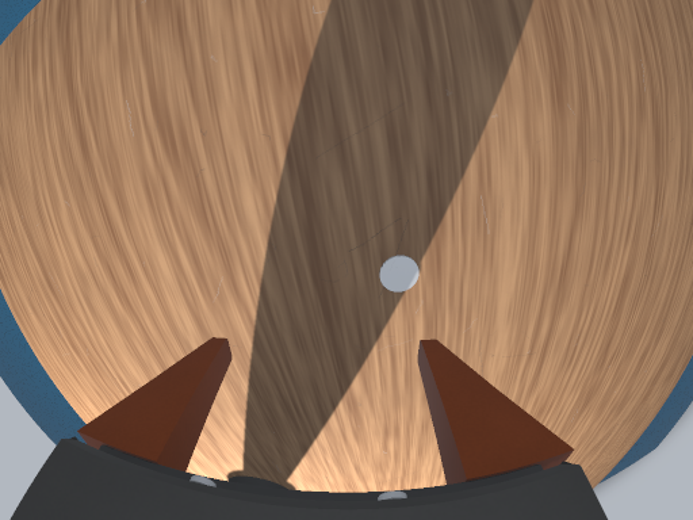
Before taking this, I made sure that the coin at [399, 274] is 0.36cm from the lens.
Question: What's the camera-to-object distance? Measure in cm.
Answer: That 0.36cm doesn't fit this picture. I'd estimate 17.7cm.

